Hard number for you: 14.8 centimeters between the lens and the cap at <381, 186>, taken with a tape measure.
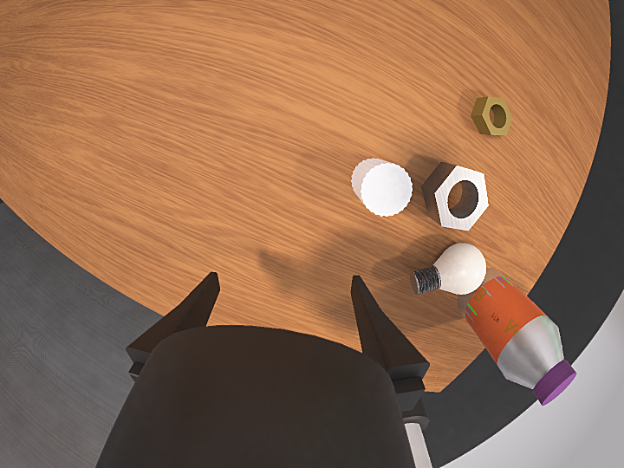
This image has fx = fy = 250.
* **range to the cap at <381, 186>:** 14.8 centimeters
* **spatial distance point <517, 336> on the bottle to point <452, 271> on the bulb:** 8 centimeters
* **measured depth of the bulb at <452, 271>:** 17.5 centimeters
